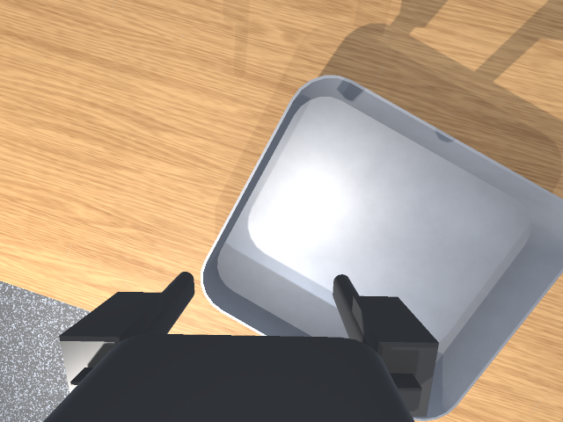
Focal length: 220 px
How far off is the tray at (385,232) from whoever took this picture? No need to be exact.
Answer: About 0.23 metres.
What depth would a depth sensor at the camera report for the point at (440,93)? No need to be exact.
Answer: That's 0.22 metres.
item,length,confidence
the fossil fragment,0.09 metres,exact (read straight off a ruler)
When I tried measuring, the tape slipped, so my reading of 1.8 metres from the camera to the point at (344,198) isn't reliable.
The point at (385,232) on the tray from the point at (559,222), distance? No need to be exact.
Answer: Close to 0.14 metres.
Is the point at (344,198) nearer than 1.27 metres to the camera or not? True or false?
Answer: true
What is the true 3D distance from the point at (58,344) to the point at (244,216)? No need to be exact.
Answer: About 1.42 metres.
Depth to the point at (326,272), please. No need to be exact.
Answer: It's 0.24 metres away.
